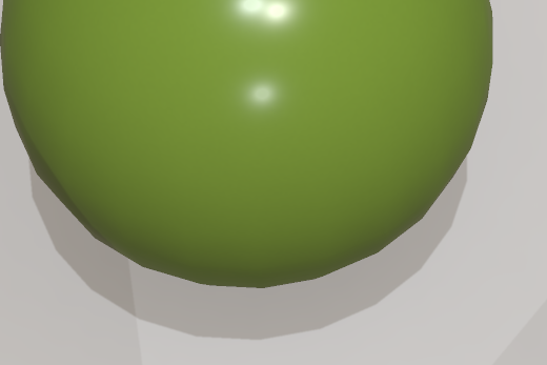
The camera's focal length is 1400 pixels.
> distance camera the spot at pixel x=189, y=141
19 cm, roughly.
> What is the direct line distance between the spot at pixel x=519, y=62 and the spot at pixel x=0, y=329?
My estimate is 10.9 cm.
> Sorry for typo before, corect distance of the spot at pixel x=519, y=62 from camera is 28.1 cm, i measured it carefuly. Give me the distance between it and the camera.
That's given as 28.1 cm.
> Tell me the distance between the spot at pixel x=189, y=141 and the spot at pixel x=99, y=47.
I get 1.9 cm.
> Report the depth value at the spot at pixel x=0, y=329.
The depth is 25 cm.
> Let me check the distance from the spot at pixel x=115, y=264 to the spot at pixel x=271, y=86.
Straight line: 7.2 cm.
